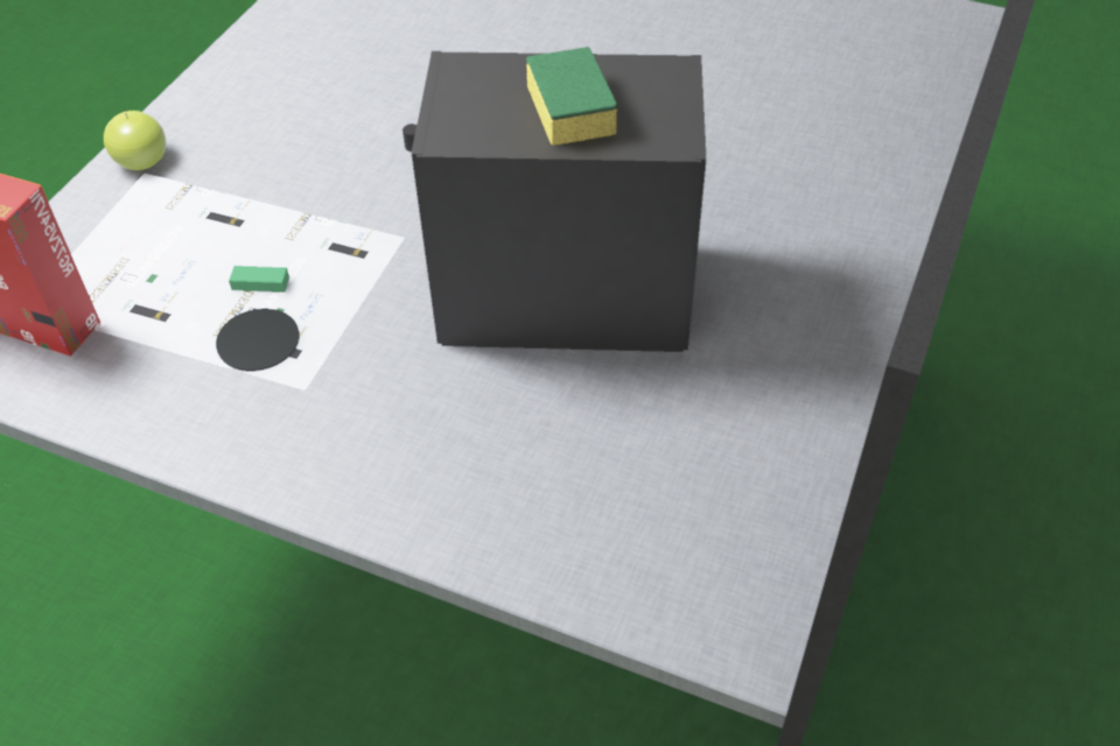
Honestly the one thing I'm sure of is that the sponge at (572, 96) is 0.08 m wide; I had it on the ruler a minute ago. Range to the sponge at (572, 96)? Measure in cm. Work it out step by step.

True span ~ 8.0 cm (as stated)
Endpoints: (534, 102), (609, 88)
Span in the image = sqrt((609 - 534)**2 + (102 - 88)**2) = 76 px
Focal length ~ 1220 px
Distance from the camera = focal length * true span / span in the image = 1220 * 8.0 / 76 = 128.4 cm
